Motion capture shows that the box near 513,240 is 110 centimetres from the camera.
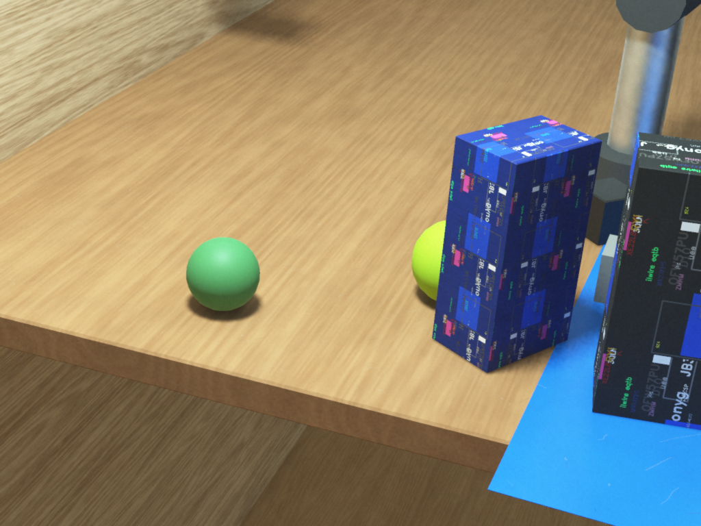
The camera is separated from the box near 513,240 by 110 centimetres.
